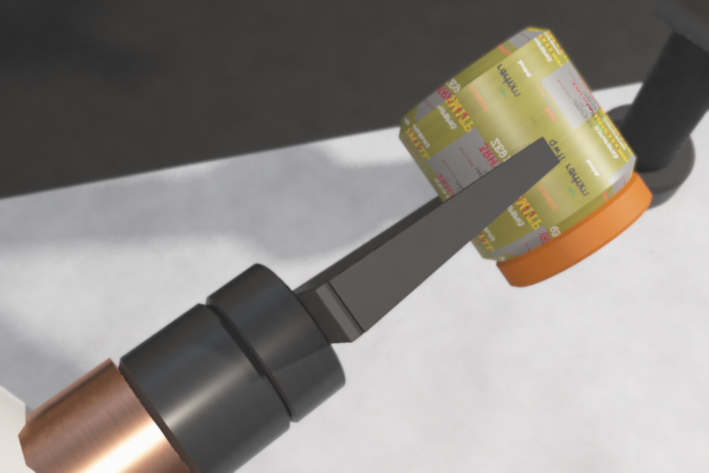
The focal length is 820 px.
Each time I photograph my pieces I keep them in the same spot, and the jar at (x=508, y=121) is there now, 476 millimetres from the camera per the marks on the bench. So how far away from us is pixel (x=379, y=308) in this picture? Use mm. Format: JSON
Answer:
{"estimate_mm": 409}
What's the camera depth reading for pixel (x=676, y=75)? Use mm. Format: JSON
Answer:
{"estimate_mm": 706}
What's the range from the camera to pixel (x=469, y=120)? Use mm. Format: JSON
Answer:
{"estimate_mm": 480}
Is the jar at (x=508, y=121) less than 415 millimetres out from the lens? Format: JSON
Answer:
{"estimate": false}
